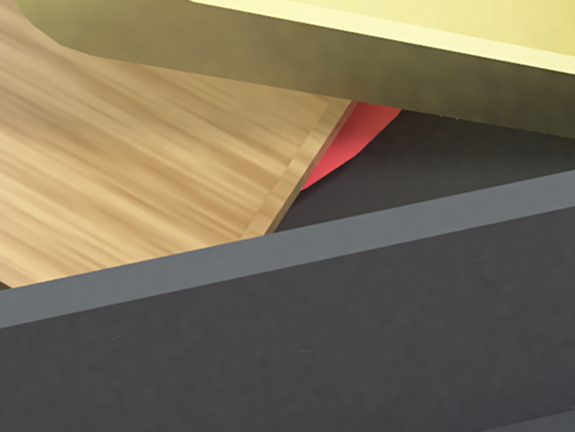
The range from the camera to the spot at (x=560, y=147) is 79 centimetres.
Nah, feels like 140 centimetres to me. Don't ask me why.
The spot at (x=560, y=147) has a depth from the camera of 79 centimetres.
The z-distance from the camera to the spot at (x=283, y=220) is 77 centimetres.
